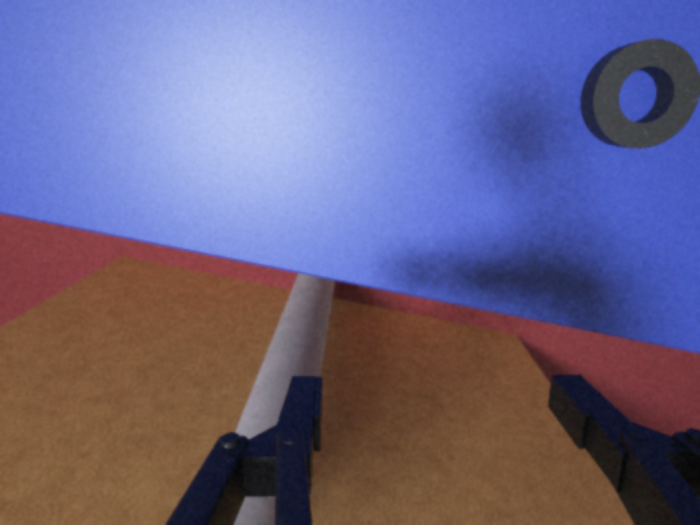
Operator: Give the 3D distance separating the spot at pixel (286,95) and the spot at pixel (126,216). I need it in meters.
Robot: 0.137 m
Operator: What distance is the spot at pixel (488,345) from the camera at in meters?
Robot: 1.25 m
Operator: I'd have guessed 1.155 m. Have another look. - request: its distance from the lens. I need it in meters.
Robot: 1.25 m
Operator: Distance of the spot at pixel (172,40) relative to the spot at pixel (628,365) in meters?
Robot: 1.436 m
